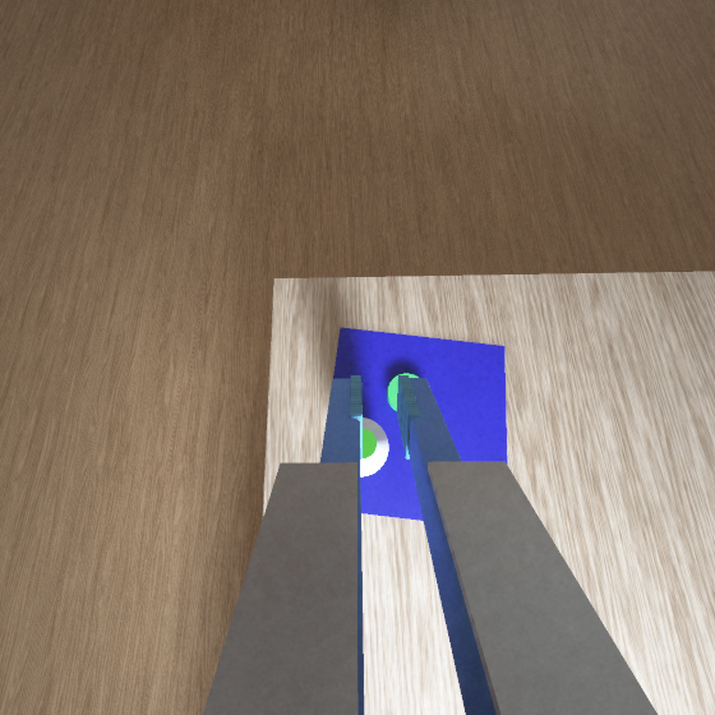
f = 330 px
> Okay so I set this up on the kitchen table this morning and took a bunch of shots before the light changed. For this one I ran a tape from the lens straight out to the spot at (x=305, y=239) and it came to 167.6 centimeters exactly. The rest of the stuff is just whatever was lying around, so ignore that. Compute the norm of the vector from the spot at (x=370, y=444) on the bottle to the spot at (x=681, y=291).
70.3 centimeters
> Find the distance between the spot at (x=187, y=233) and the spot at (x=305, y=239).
59.6 centimeters
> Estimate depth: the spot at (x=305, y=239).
167.6 centimeters
